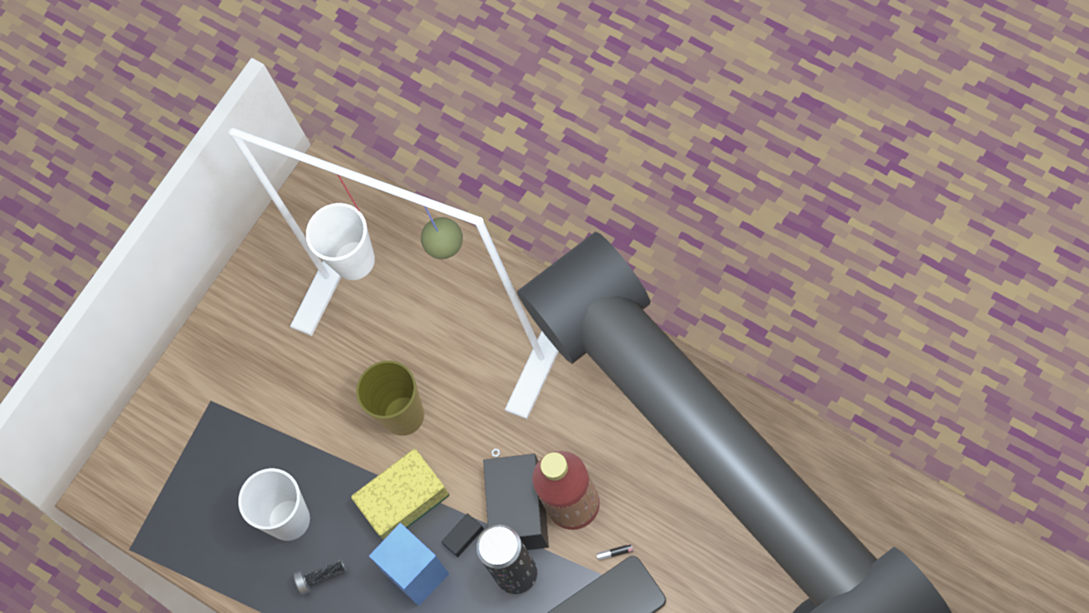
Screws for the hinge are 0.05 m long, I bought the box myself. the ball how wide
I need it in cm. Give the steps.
Distance from the camera ≈ 259.8 cm
Endpoints: (421, 238), (462, 238)
Apparent size = 462 - 421 = 41 px
Focal length ≈ 2290 px
Physical size = distance from the camera * apparent size / focal length = 259.8 * 41 / 2290 = 4.7 cm
